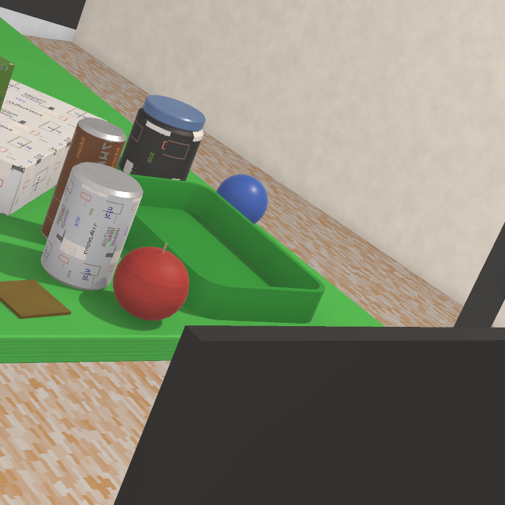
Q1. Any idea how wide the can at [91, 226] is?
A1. 7.2 centimeters

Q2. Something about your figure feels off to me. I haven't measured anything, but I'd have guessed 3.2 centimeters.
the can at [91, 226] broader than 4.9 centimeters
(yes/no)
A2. yes

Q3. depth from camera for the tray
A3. 146.3 centimeters

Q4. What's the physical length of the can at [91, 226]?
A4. 12.6 centimeters

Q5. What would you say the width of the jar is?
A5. 8.6 centimeters

